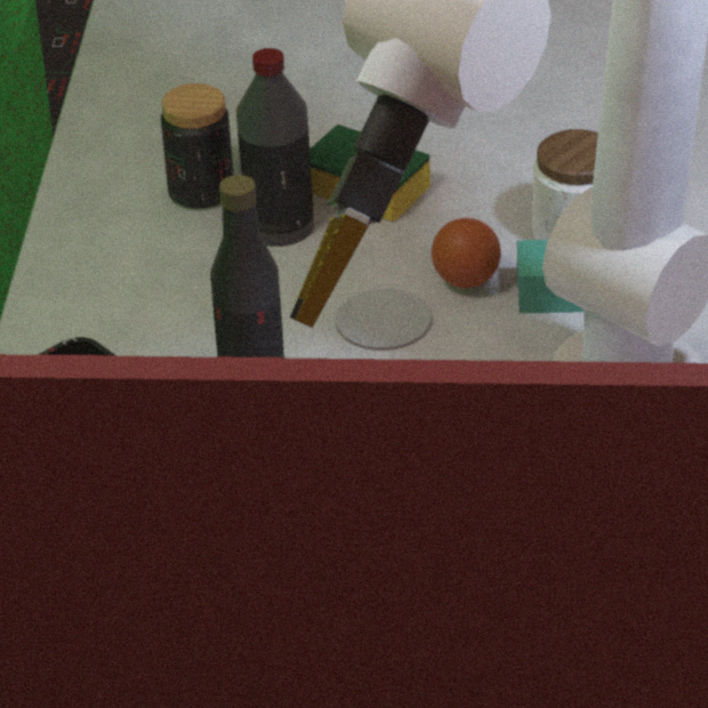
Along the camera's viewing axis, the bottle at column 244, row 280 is 7.2 feet out.
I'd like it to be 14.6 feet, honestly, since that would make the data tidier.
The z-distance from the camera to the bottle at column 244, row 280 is 7.2 feet.
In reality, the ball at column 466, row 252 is 0.2 feet wide.
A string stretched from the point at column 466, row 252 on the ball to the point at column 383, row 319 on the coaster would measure 0.3 feet.
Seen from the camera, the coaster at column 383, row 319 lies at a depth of 7.8 feet.
